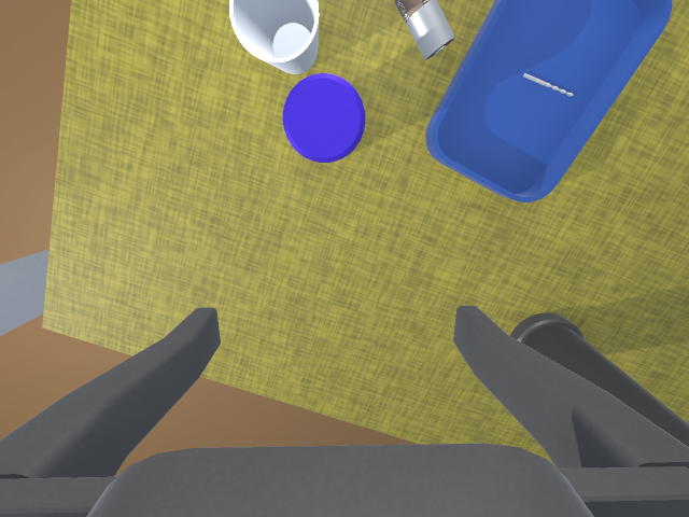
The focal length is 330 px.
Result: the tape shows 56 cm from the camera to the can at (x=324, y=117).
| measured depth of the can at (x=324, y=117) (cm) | 56 |
